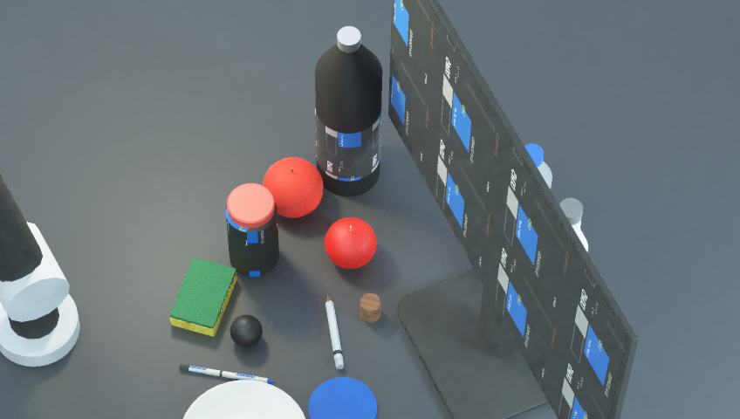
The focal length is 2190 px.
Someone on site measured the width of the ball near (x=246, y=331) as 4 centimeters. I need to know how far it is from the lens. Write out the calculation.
Physical size = 4.0 cm (as stated)
Edge pixels: (230, 330), (262, 330)
Size in the image = 262 − 230 = 32 px
Distance = focal length × physical size / size in the image = 2190 × 4.0 / 32 = 273.8 cm
